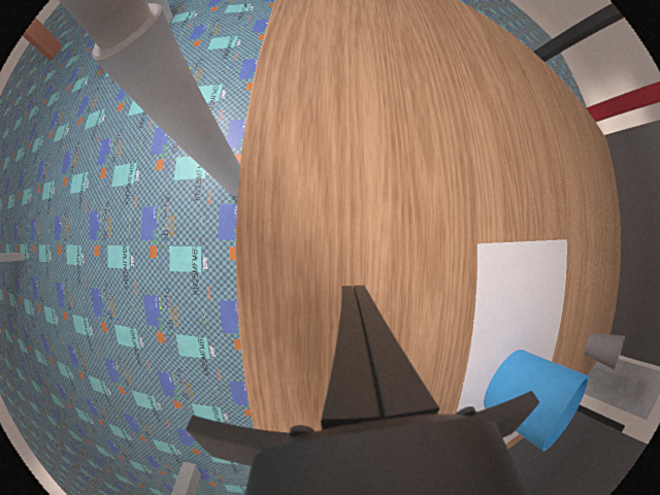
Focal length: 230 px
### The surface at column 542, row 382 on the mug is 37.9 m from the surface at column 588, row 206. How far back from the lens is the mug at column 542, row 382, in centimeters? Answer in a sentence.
That's 12.9 cm.

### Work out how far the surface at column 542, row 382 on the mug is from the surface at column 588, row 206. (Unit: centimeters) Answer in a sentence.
That 37.9 m doesn't fit this picture. I'd estimate 37.9 cm.

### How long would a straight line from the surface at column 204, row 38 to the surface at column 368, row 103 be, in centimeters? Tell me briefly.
approx 132.3 cm

